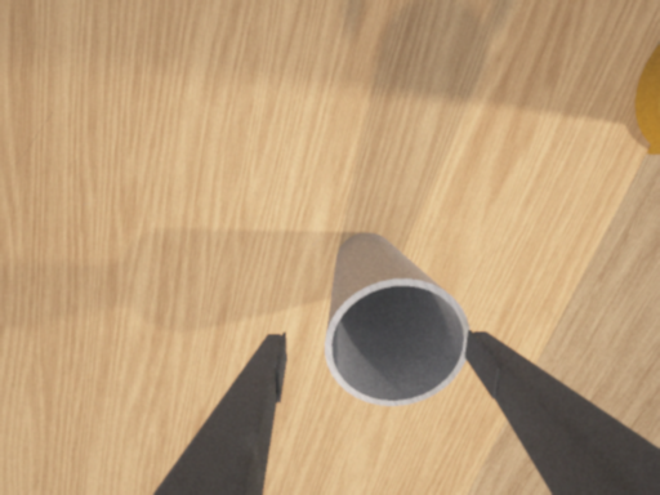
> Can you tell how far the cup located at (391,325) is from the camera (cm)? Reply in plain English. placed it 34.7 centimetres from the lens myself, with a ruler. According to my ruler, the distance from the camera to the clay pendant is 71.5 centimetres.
The cup located at (391,325) is at a depth of 34.7 centimeters.
